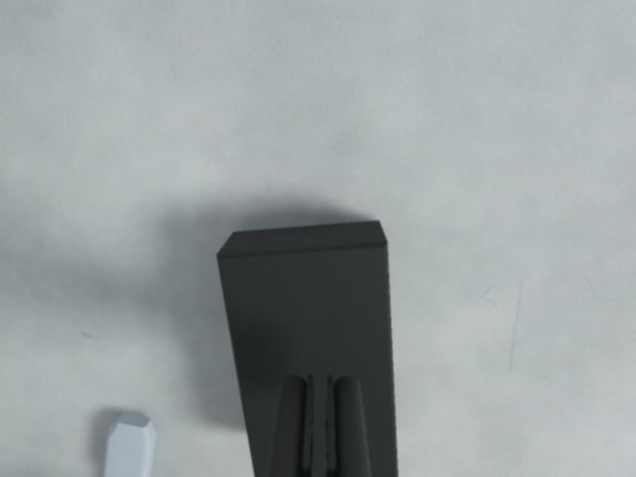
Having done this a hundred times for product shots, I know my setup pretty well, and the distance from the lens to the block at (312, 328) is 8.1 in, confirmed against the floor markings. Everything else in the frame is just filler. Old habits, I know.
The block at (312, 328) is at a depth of 8.1 in.
